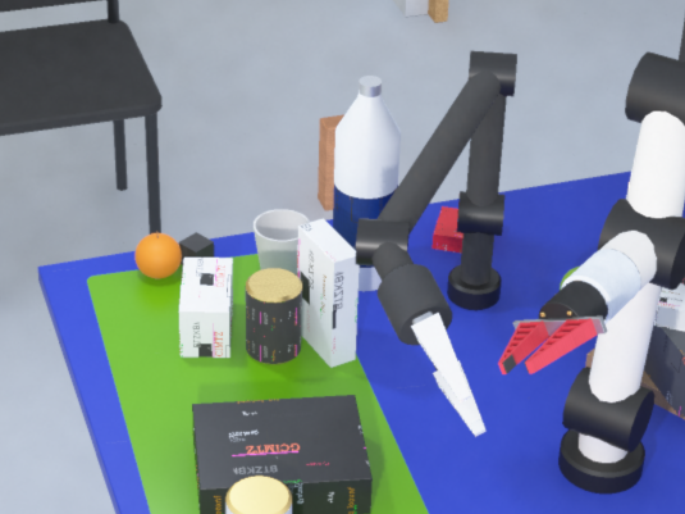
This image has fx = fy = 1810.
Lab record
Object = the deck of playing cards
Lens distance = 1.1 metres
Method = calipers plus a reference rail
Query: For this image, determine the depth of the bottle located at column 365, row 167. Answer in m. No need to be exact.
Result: About 2.4 metres.
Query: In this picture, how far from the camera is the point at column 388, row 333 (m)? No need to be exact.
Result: 2.5 metres or so.
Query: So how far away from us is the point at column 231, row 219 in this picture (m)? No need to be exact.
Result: Maybe 4.4 metres.
